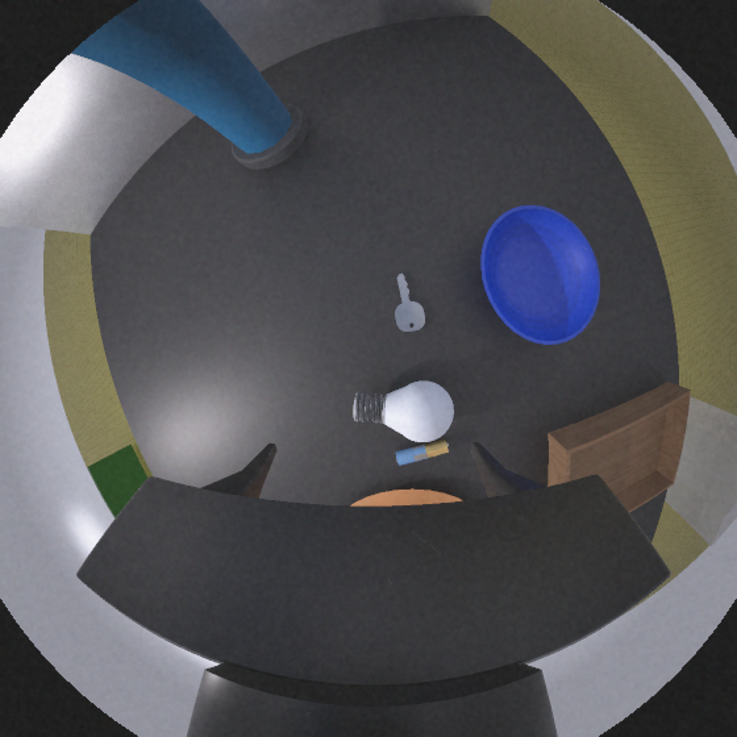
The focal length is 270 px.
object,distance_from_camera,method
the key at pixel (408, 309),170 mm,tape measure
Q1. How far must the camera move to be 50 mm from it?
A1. 120 mm

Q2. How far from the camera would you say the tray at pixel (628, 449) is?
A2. 158 mm

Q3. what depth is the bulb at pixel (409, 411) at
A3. 148 mm

